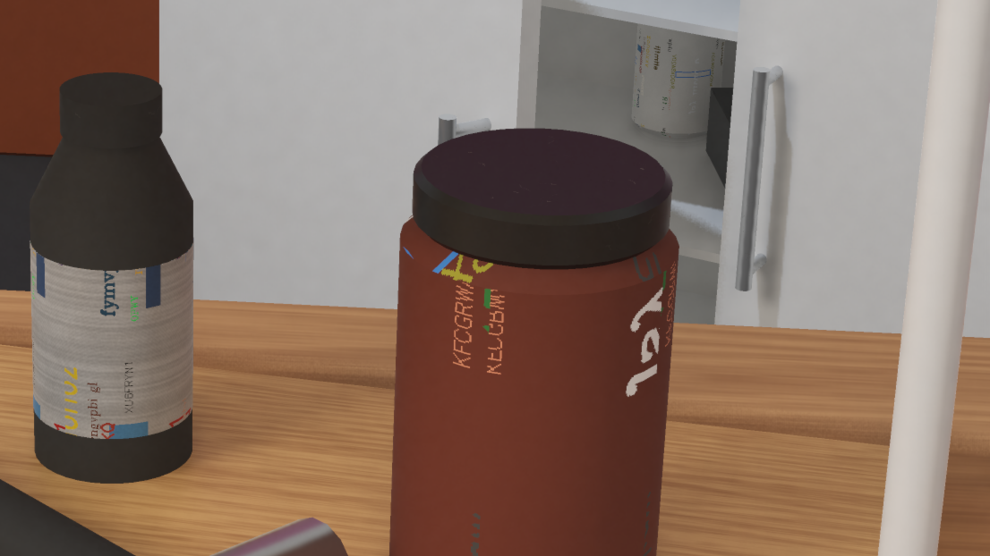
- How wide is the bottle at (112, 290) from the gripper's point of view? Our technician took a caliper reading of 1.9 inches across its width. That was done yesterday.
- 1.9 inches
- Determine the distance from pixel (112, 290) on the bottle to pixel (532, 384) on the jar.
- 6.1 inches
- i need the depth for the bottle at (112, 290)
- 34.8 inches
